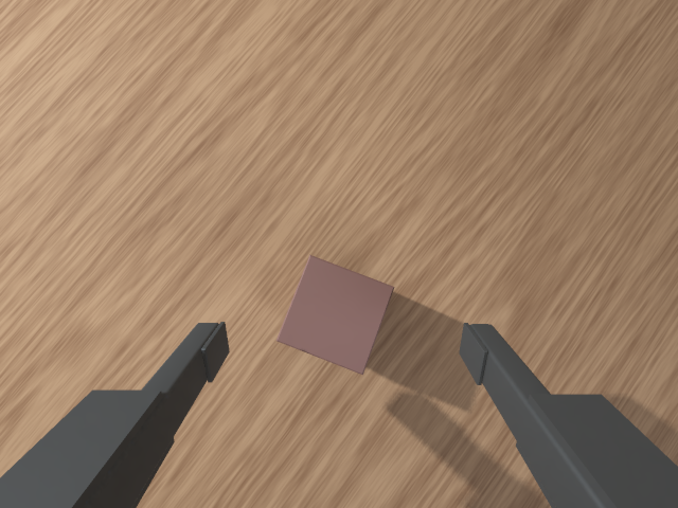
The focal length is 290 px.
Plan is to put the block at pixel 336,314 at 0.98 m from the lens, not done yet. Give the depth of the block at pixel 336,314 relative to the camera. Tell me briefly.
Estimated at 0.142 m.
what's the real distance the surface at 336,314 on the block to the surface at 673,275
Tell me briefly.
~0.224 m
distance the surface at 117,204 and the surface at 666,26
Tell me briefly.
About 0.402 m, straight-line.
